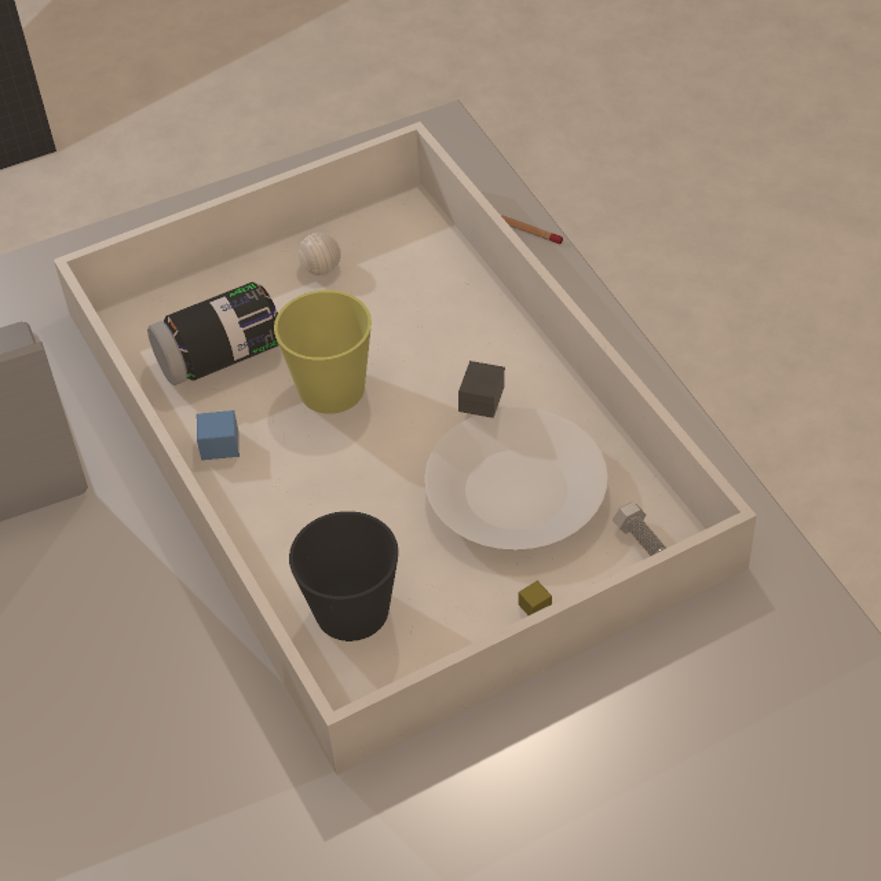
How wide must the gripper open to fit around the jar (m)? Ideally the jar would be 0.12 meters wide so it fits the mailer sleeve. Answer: 0.06 meters
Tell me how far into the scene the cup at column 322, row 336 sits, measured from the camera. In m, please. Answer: 1.64 meters
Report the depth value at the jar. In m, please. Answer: 1.62 meters
